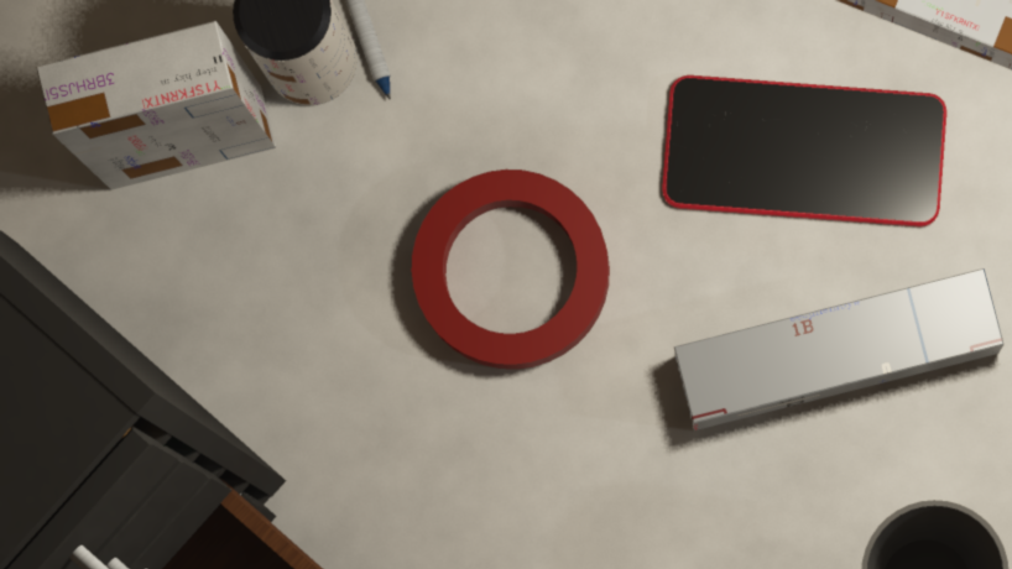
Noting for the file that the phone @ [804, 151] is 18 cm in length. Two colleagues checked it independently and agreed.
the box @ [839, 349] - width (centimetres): 5
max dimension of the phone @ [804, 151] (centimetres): 18
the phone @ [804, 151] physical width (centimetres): 9
